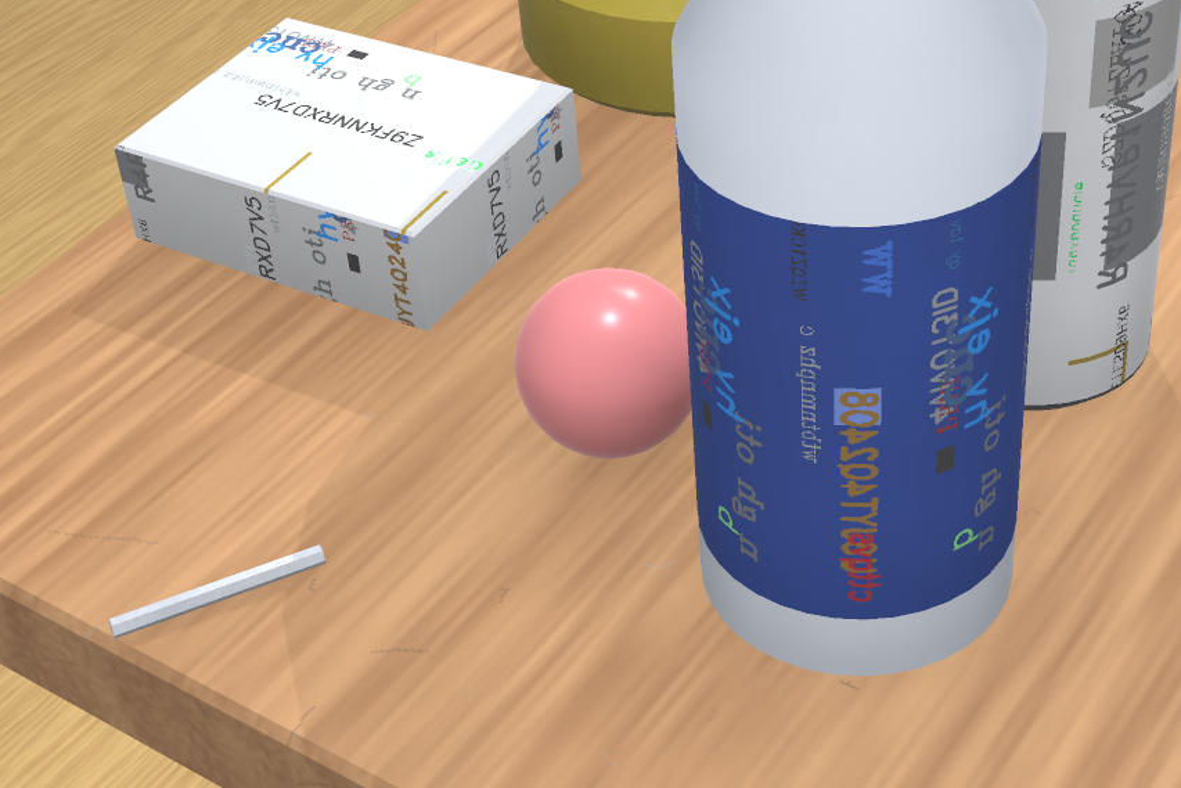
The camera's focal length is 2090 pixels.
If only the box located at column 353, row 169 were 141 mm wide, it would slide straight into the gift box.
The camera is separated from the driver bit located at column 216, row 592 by 416 mm.
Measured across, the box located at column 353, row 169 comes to 99 mm.
